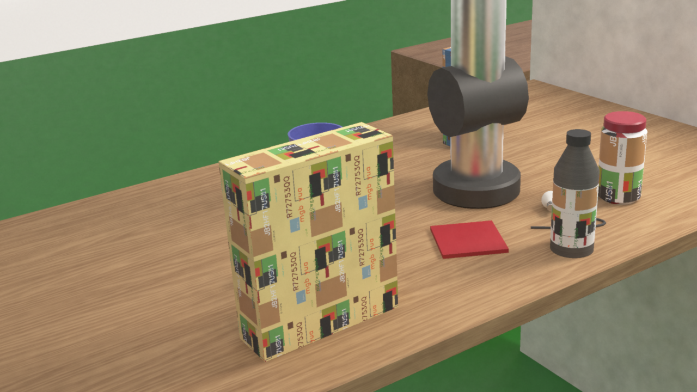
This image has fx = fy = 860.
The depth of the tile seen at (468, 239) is 1.168 m.
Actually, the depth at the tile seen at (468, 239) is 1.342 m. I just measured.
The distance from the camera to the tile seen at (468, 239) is 1.342 m.
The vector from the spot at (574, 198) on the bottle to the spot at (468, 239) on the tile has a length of 0.183 m.
